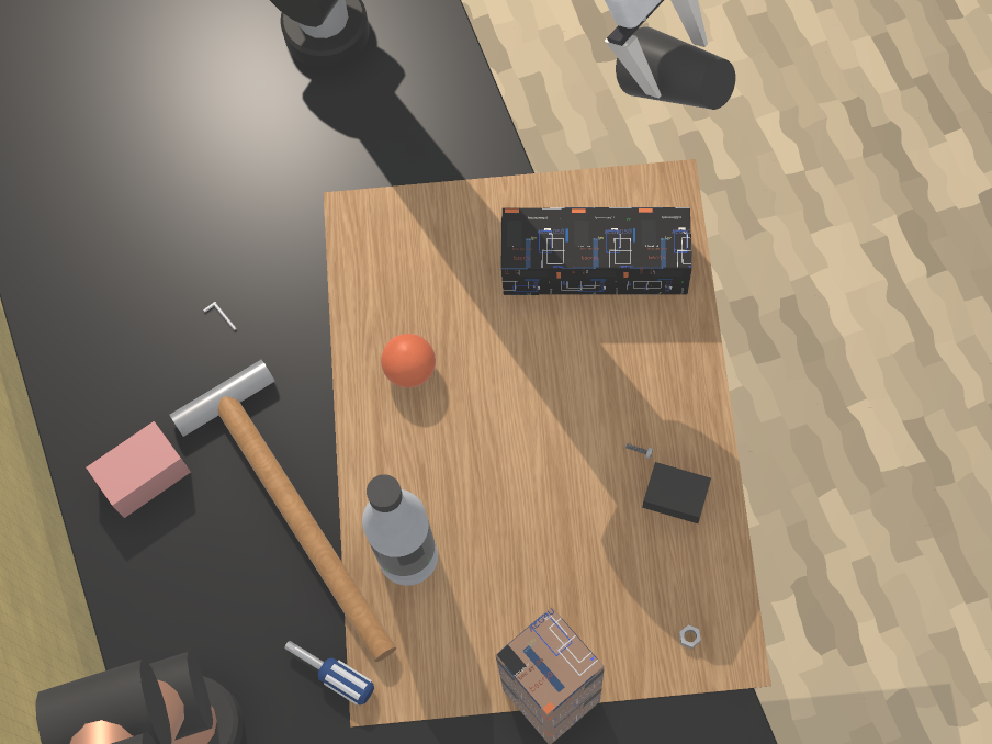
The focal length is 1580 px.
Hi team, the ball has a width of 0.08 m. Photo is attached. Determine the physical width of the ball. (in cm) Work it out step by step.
True size = 8.0 cm (your figure)
There's nothing to calculate: the width is 8.0 cm.
